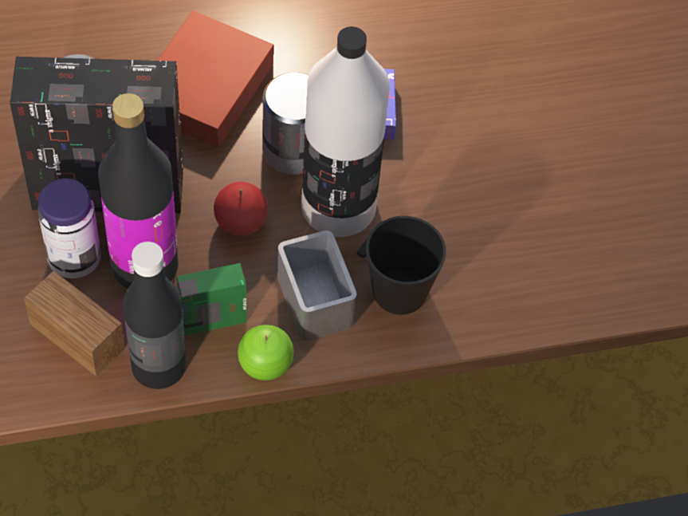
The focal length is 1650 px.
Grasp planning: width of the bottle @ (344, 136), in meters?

0.09 metres

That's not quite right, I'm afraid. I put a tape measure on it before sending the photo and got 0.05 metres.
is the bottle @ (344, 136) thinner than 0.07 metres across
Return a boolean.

True

